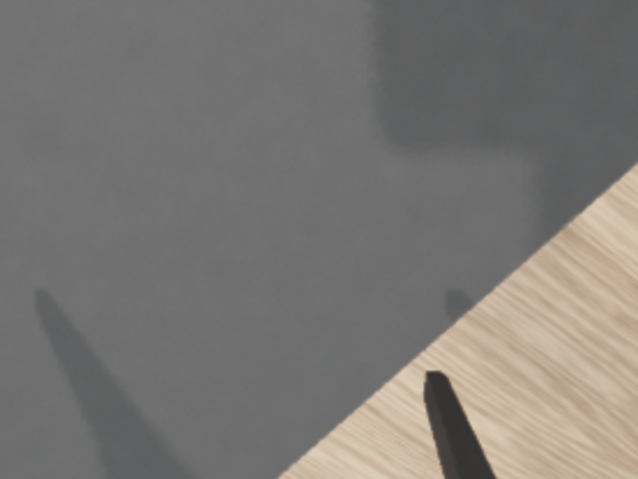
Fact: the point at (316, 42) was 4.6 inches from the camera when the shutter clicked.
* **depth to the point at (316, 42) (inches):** 4.6
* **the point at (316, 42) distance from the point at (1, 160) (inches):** 1.6
